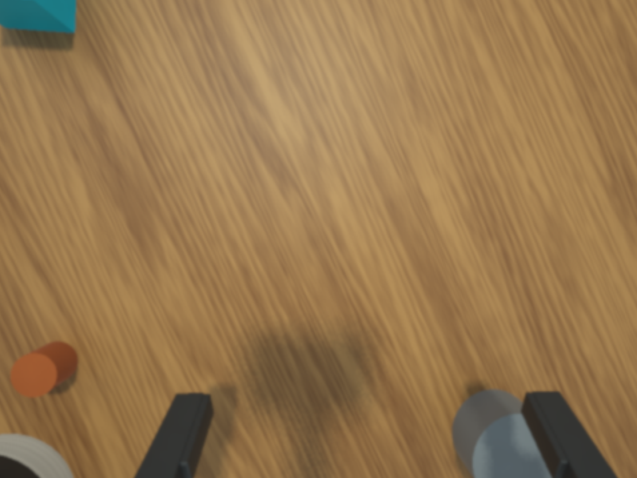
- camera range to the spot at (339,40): 0.19 m.
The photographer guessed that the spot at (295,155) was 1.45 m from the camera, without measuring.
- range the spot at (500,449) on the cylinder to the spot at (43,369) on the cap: 0.2 m.
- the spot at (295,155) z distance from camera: 0.19 m.
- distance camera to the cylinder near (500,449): 0.18 m.
